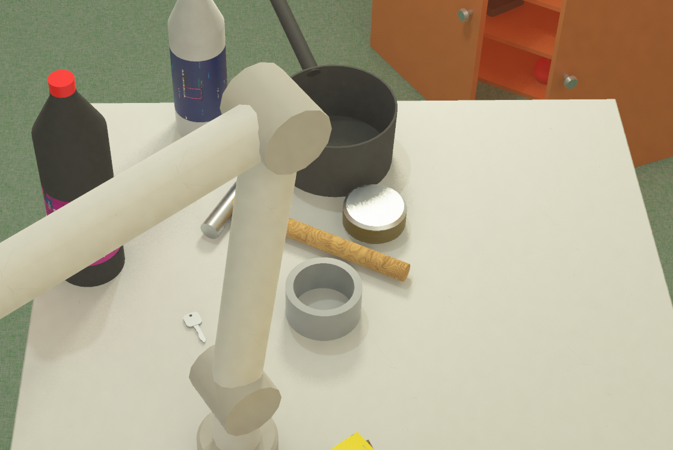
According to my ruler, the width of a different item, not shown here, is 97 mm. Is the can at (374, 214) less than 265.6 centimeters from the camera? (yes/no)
yes

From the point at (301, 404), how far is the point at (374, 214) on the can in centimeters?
approx. 29.7 centimeters

